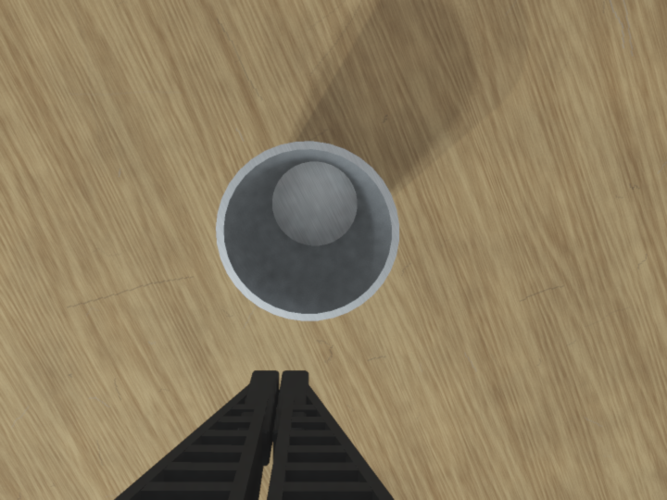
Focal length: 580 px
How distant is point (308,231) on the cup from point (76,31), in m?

0.153m.

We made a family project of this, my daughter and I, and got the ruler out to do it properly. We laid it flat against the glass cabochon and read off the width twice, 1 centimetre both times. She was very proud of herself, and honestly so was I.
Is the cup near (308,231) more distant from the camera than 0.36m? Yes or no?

No.

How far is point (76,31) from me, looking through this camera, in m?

0.289m.

